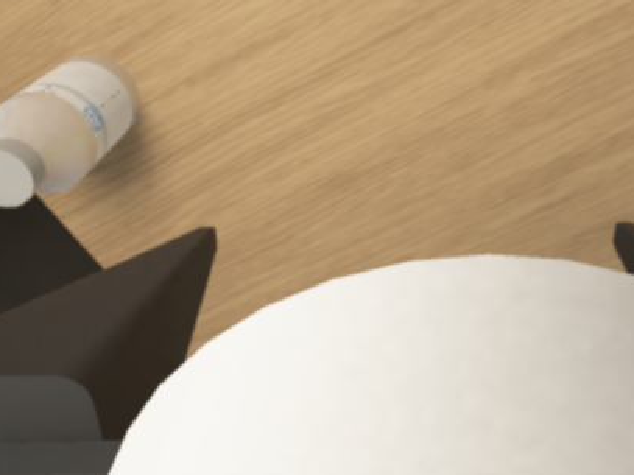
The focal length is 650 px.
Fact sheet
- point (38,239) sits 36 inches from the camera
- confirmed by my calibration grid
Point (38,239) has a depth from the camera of 36 inches.
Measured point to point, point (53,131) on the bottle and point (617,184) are 17.2 inches apart.
